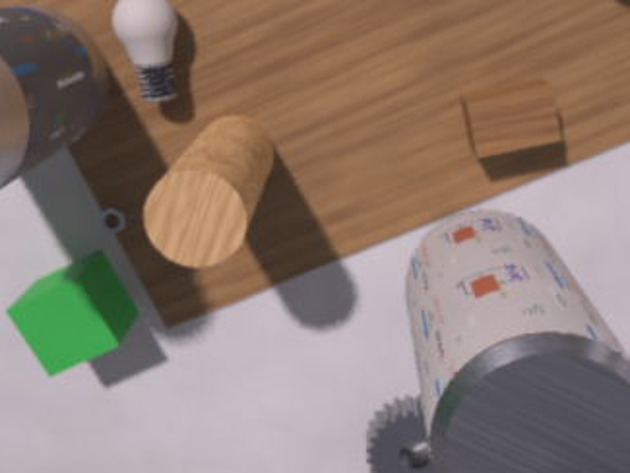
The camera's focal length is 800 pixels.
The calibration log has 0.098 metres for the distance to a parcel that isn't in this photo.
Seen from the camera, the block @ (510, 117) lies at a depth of 0.293 metres.
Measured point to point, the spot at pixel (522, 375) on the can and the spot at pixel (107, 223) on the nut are 0.188 metres apart.
